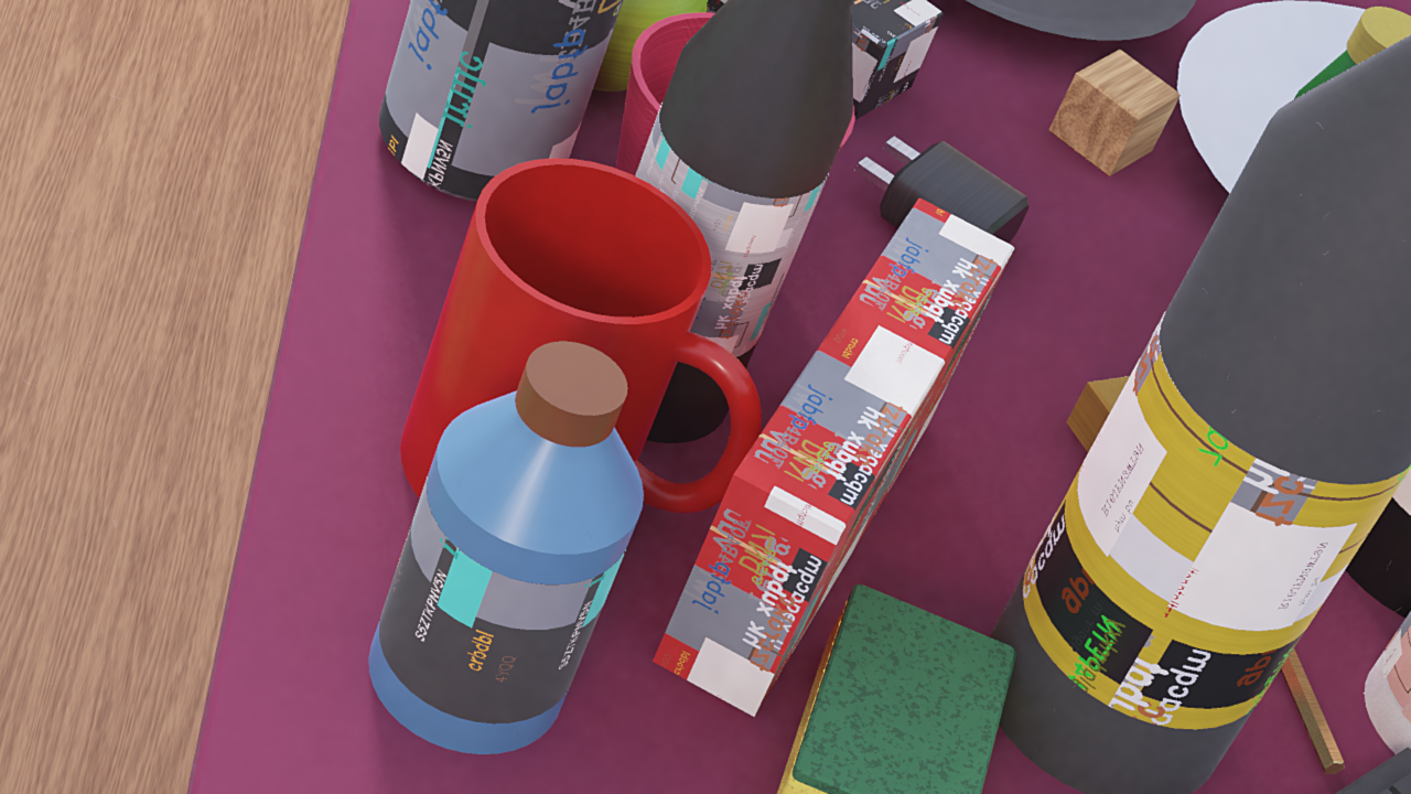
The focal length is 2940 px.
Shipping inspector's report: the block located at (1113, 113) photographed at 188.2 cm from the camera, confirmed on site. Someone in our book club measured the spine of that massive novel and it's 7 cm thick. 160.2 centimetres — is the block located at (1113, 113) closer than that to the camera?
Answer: No.
